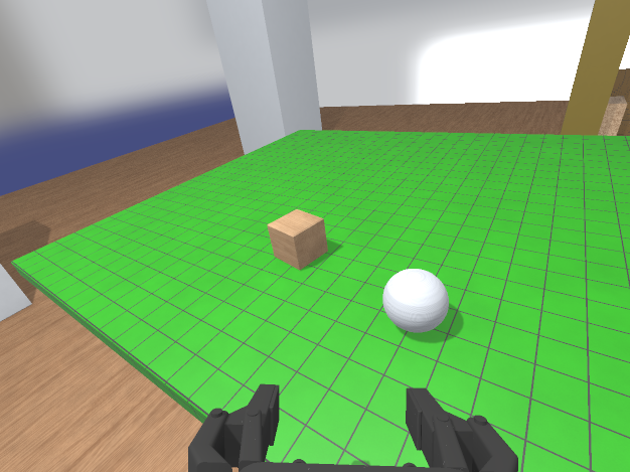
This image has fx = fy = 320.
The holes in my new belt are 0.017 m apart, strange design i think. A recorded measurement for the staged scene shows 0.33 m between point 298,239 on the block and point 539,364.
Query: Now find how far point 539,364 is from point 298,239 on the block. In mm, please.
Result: 330 mm
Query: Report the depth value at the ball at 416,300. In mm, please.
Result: 342 mm
